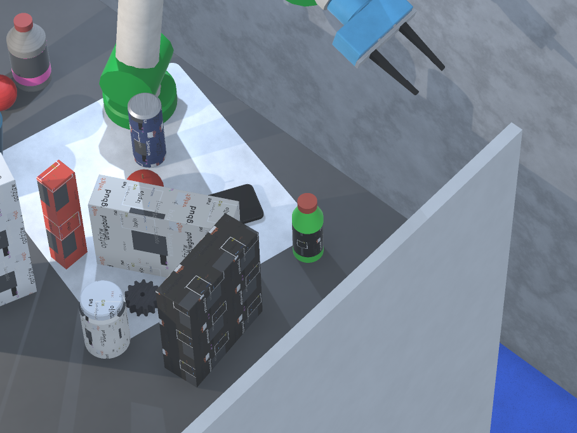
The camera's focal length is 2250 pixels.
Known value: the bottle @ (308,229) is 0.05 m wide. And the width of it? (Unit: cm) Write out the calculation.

Real size = 5.0 cm (as stated)
Answer: 5.0 cm
